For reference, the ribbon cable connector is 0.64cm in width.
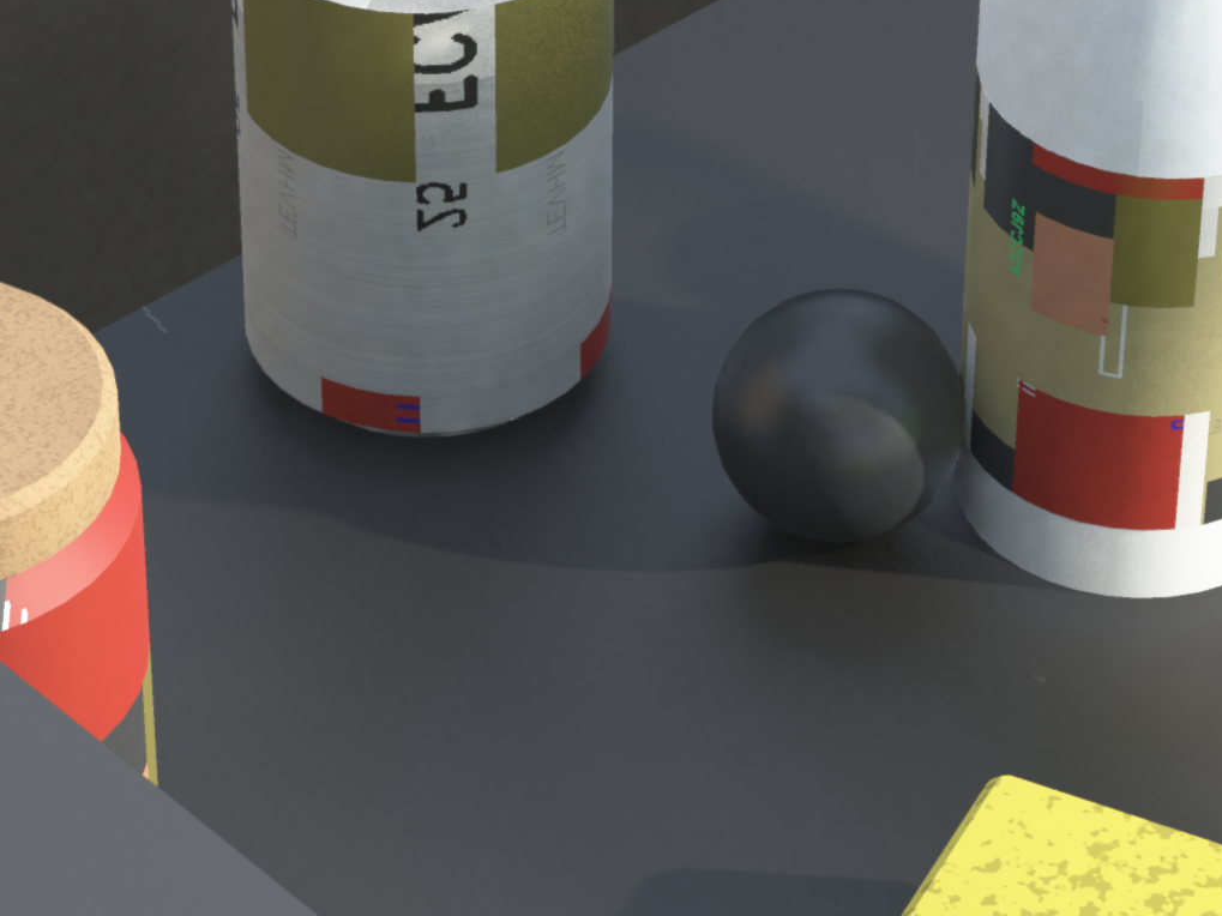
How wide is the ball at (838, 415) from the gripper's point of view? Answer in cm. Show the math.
Depth ≈ 103.6 cm
Edge pixels: (734, 485), (943, 345)
Size in pixels = √((943 - 734)² + (485 - 345)²) = 252 px
Focal length ≈ 6200 px
Real size = depth × size in pixels / focal length = 103.6 × 252 / 6200 = 4.2 cm
